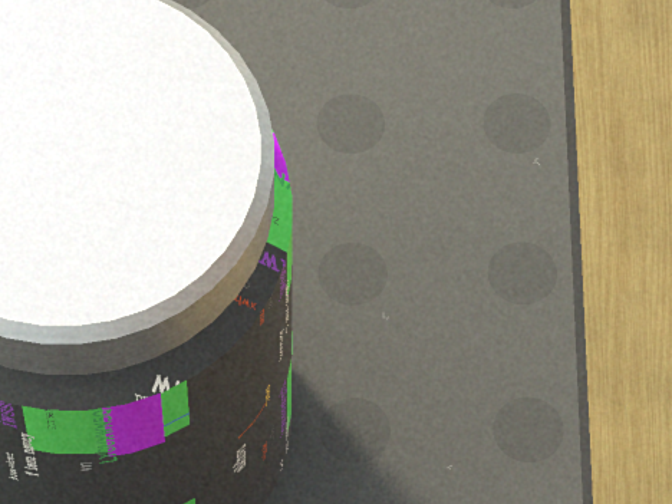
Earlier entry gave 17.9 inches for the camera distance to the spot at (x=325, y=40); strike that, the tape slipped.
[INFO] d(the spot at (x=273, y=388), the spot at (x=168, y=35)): 2.6 inches.
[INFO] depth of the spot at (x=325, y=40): 24.1 inches.
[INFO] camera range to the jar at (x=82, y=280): 18.7 inches.
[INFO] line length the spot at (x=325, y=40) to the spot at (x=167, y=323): 5.8 inches.
